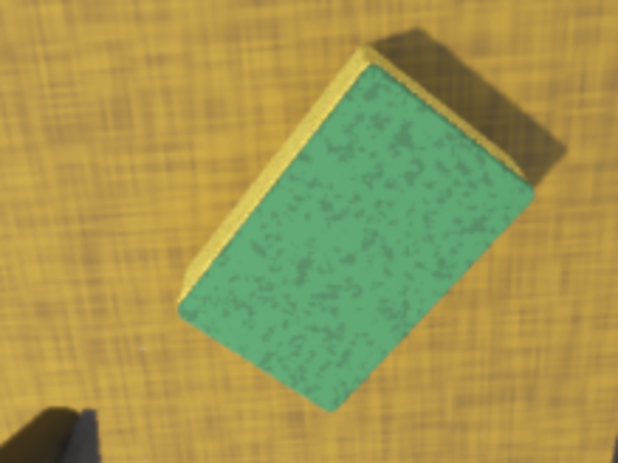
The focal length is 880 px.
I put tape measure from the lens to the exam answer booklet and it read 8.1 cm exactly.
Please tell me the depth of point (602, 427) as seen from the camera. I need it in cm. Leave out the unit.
38.4

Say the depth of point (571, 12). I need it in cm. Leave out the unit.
31.6

